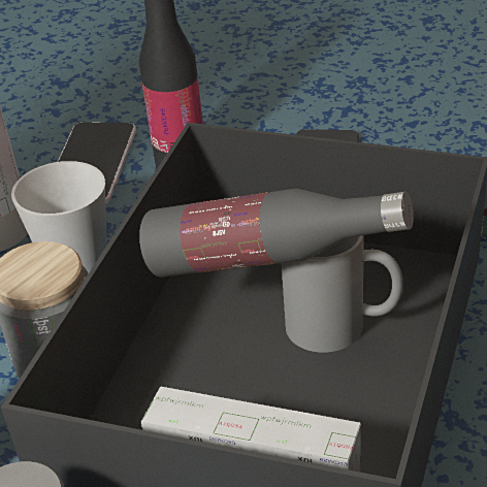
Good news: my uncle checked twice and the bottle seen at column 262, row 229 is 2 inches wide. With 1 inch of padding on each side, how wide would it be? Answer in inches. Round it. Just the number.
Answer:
4
